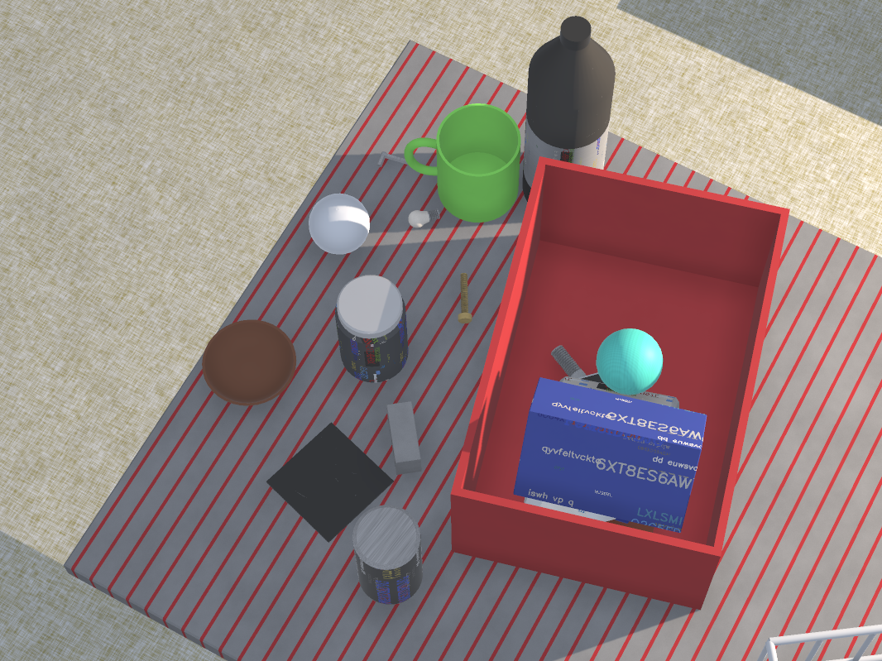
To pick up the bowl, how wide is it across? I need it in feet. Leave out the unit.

0.3

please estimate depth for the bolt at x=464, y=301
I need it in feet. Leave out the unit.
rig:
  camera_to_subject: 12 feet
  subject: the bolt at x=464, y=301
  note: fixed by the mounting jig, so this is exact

12

